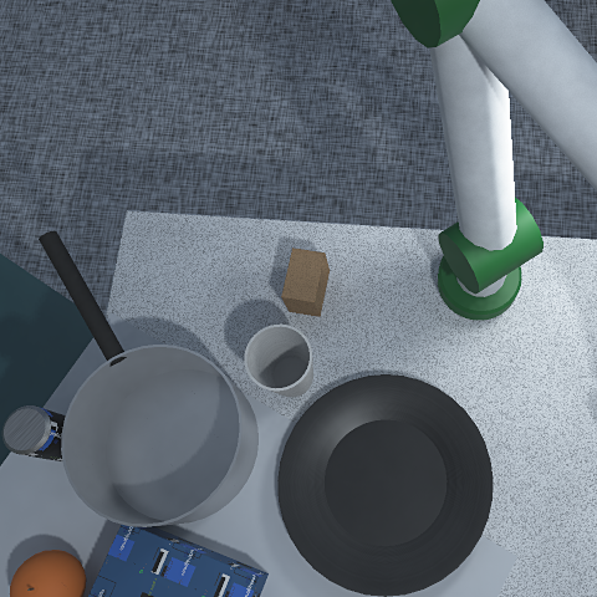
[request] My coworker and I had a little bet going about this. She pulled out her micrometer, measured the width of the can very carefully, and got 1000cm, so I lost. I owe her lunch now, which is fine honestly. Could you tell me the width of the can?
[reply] It looks closer to 5.8cm, so I'd double-check that 1000cm.
